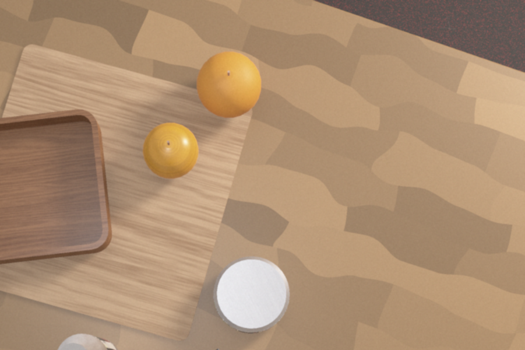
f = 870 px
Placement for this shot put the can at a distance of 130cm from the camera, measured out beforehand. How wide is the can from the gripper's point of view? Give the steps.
Depth = 130.0 cm, as given
Opposite edges: (214, 294), (289, 294)
Size in pixels = 289 - 214 = 75 px
Real size = depth × size in pixels / focal length = 130.0 × 75 / 870 = 11.2 cm
